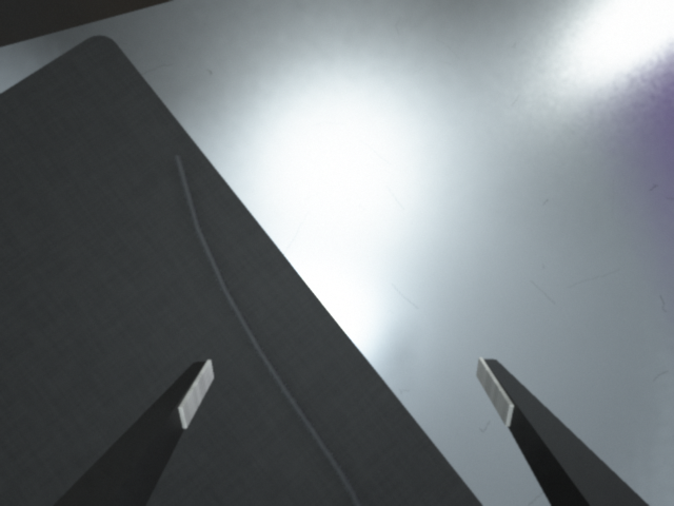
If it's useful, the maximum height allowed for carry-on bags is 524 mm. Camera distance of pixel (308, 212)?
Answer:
188 mm
